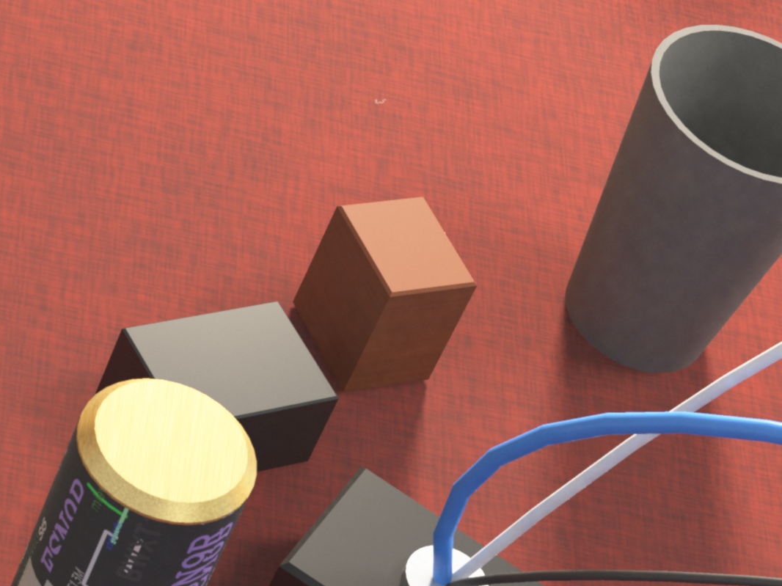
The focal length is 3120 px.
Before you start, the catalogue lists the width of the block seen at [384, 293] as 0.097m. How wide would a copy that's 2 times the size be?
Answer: 0.194m
